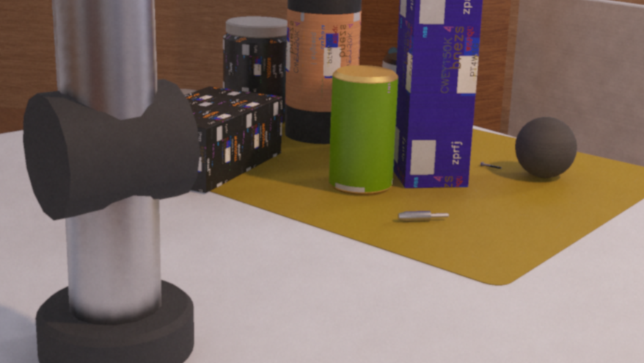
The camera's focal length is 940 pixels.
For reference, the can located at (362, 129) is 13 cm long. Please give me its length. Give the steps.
Physical size = 13.0 cm (your figure)
There's nothing to calculate: the length is 13.0 cm.
